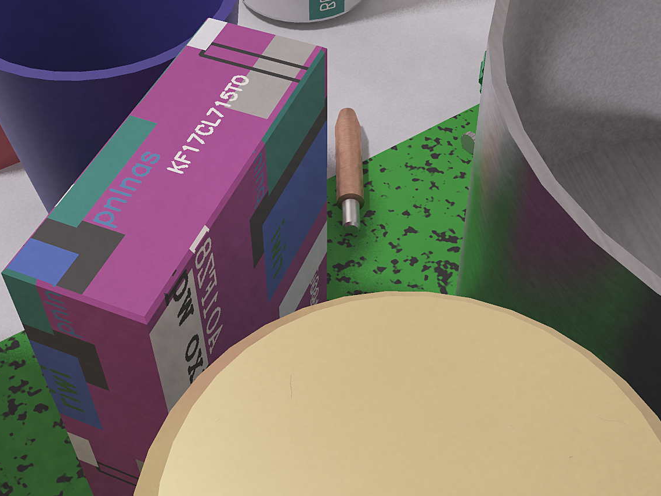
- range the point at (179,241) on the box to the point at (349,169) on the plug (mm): 139
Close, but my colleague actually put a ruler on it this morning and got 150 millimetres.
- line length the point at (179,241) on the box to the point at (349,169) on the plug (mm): 150
